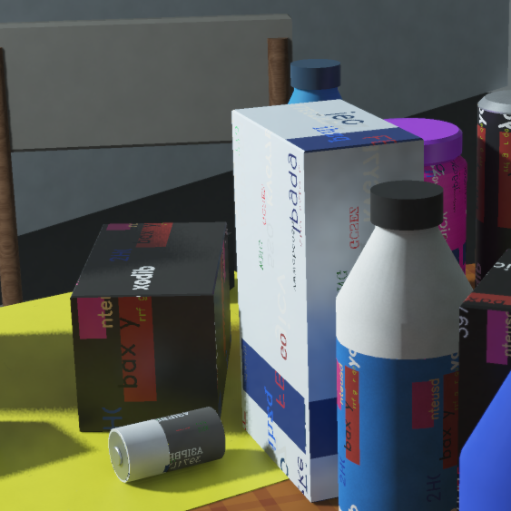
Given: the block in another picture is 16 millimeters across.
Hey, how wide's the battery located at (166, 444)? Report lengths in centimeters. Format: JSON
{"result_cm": 2.6}

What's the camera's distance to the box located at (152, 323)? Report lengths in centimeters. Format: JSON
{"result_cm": 77.5}

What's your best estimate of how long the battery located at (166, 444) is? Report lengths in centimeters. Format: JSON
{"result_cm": 5.5}

